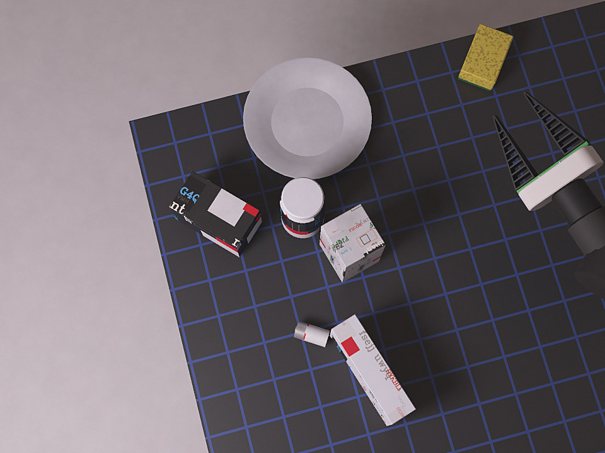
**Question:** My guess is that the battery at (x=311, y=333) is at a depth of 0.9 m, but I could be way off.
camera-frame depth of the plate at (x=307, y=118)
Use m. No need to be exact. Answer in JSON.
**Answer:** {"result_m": 1.5}

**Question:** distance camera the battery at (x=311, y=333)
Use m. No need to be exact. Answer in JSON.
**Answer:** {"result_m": 1.4}

